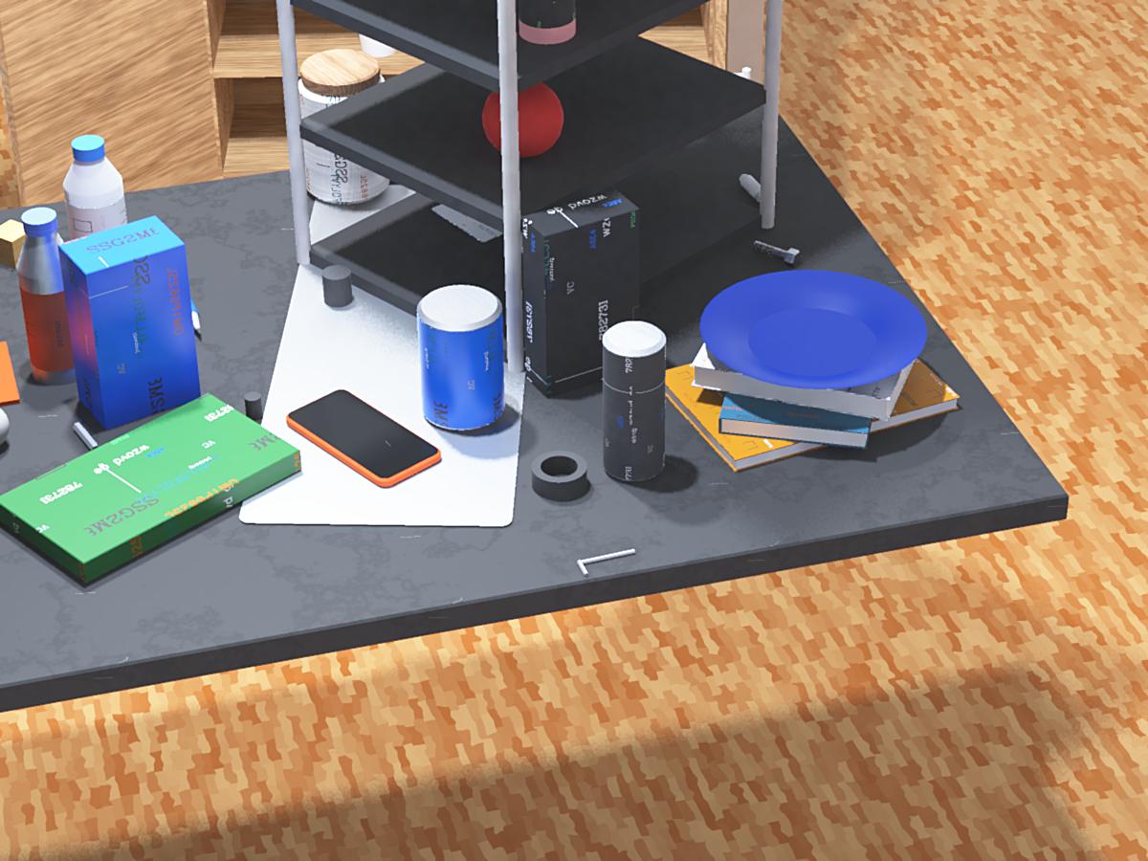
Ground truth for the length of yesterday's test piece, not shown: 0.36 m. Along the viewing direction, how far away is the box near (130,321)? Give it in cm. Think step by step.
Real size ~ 17.2 cm
Edge pixels: (118, 227), (144, 416)
Size in the image = sqrt((144 - 118)**2 + (416 - 227)**2) = 191 px
Focal length ~ 2640 px
Distance = focal length * real size / size in the image = 2640 * 17.2 / 191 = 237.7 cm
